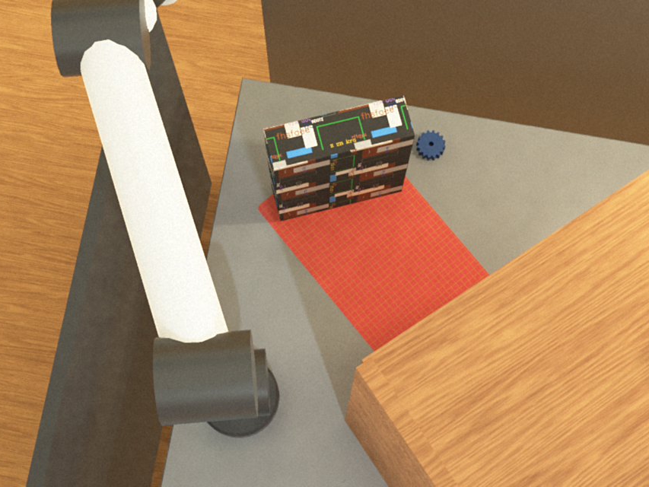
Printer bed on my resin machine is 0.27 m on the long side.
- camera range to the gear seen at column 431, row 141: 1.89 m
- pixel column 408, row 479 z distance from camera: 1.43 m
